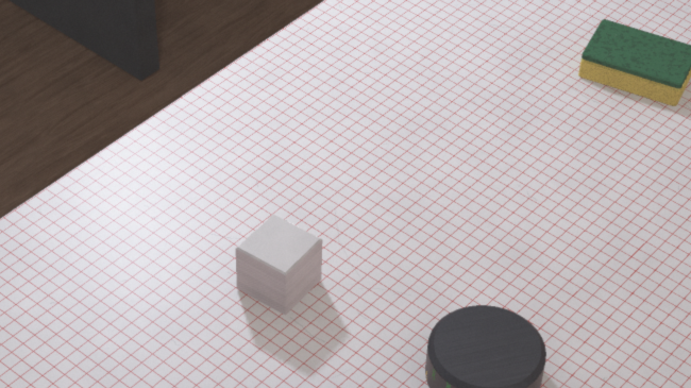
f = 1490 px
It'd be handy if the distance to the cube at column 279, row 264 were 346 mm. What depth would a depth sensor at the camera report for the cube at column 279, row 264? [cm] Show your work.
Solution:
True size ~ 6.8 cm
Opposite edges: (241, 243), (316, 284)
Size in the image = sqrt((316 - 241)**2 + (284 - 243)**2) = 85 px
Depth = focal length * true size / size in the image = 1490 * 6.8 / 85 = 119.2 cm
